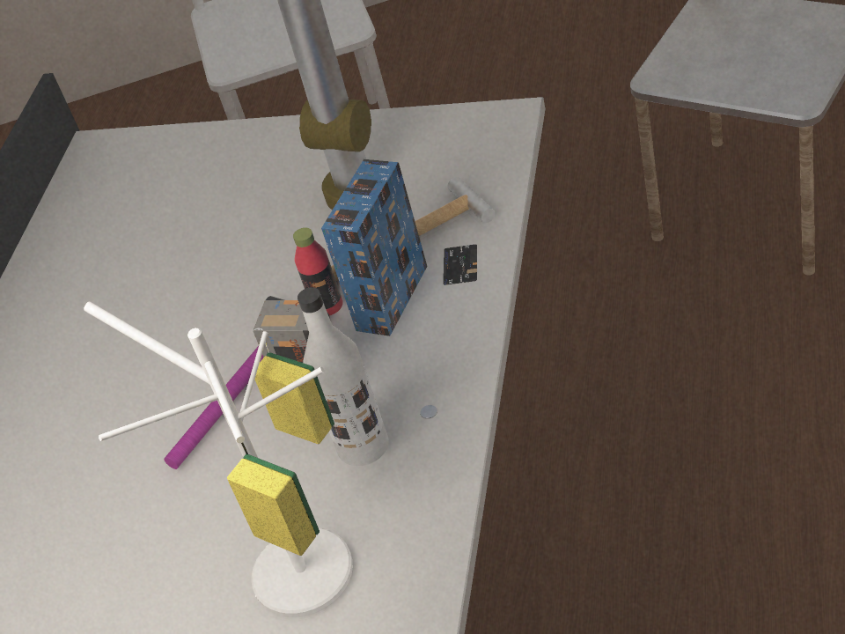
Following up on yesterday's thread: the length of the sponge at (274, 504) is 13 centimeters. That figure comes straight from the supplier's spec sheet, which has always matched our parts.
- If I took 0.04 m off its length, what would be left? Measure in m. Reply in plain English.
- It works out to 0.09 m.
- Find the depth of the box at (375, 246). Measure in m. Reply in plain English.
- Depth: 2.22 m.
